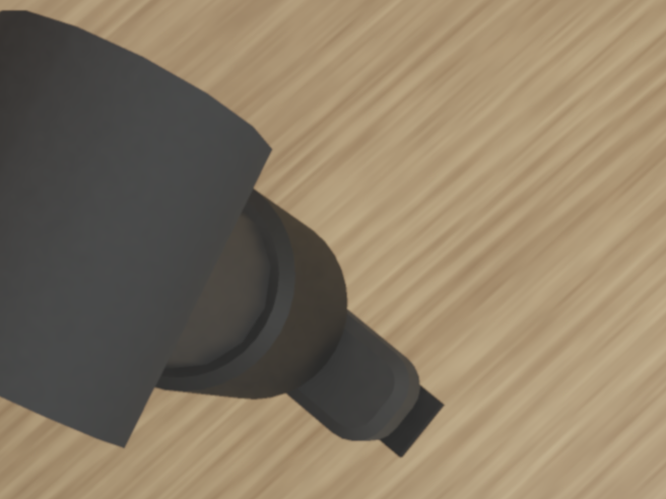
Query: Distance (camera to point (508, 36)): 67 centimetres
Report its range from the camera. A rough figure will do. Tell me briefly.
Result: That's 67 centimetres.
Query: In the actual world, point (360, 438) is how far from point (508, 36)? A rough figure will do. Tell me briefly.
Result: It comes to 32 centimetres.
